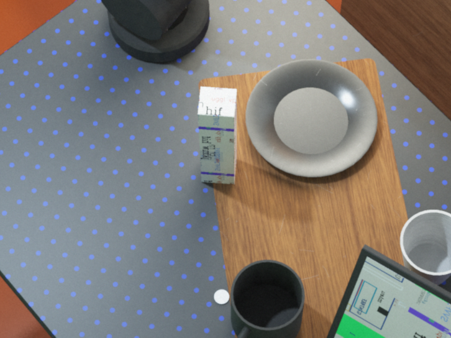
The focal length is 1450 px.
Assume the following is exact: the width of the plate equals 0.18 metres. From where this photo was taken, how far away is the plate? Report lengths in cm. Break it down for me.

Actual size = 18.0 cm (your figure)
Edge pixels: (246, 118), (377, 118)
Size in the image = 377 - 246 = 131 px
Depth = focal length * actual size / size in the image = 1450 * 18.0 / 131 = 199.2 cm
